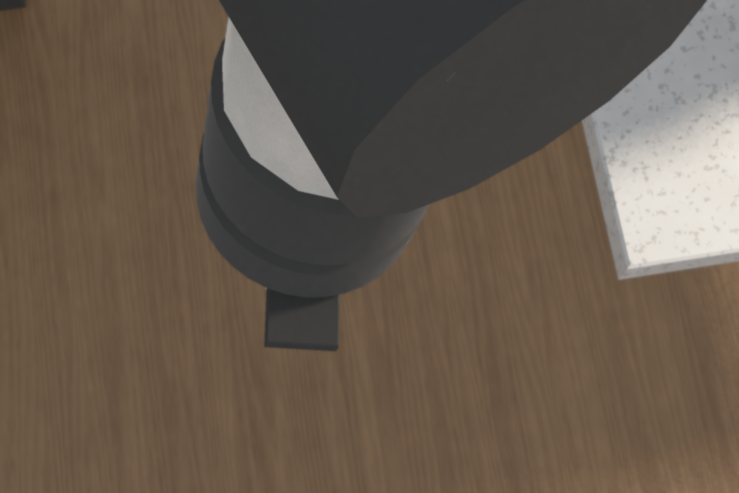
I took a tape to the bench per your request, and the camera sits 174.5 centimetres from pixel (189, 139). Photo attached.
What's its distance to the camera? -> 174.5 centimetres
